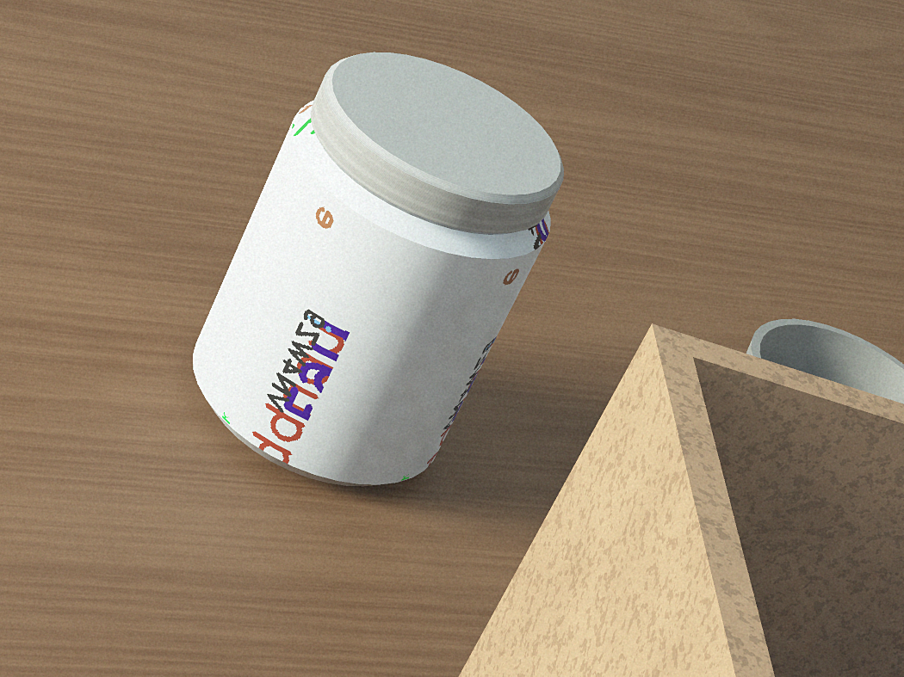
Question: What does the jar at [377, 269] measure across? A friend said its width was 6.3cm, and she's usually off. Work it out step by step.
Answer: Distance: about 81.6 cm
Edge pixels: (254, 210), (498, 332)
Apparent size = sqrt((498 - 254)^2 + (332 - 210)^2) = 273 px
Focal length: about 2610 px
Real size = distance * apparent size / focal length = 81.6 * 273 / 2610 = 8.5 cm
